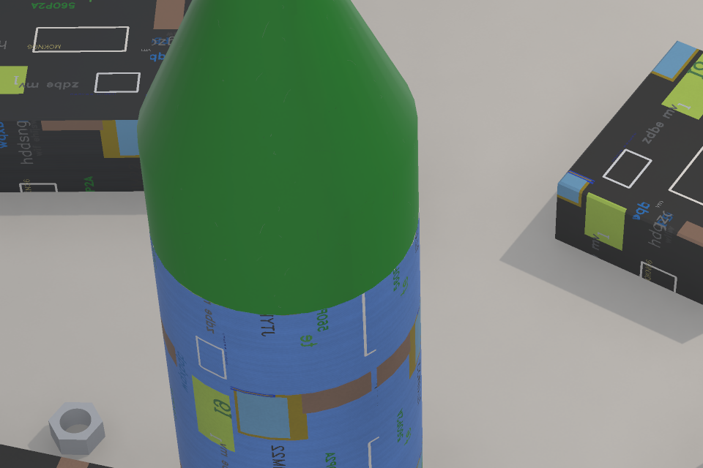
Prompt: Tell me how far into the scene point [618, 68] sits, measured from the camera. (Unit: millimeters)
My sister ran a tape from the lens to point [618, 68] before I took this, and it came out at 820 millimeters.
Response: 820 millimeters

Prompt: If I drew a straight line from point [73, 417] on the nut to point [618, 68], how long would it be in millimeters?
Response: 229 millimeters

